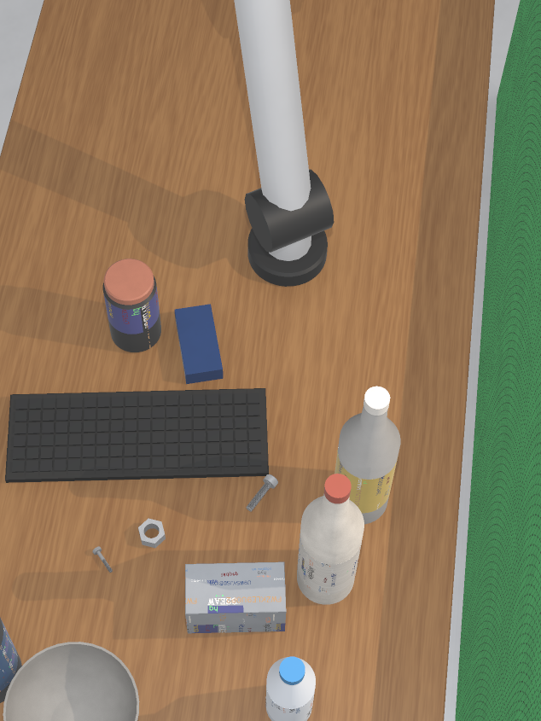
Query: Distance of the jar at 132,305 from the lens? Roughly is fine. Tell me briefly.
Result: About 6ft from the camera.
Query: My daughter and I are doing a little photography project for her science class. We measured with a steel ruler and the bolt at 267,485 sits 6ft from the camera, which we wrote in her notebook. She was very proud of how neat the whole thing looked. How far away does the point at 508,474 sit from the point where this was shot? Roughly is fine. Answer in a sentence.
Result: It's 7ft away.
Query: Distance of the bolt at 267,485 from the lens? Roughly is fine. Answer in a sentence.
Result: The camera is 6ft from the bolt at 267,485.
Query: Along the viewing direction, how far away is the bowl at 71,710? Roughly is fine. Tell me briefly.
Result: 6ft from the camera.
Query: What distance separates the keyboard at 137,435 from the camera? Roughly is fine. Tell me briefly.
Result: Depth: 6ft.
